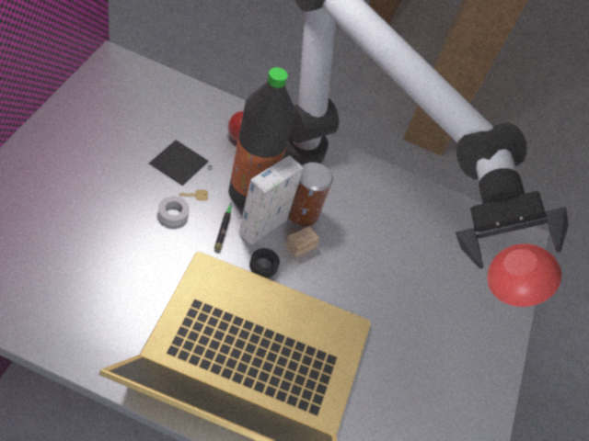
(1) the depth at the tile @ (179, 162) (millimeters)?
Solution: ~1342 millimetres
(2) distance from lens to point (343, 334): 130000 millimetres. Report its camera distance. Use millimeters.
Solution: About 1176 millimetres, going by the photo. Is 130000 millimetres a typo?
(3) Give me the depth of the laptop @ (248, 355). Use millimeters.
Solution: ~1118 millimetres
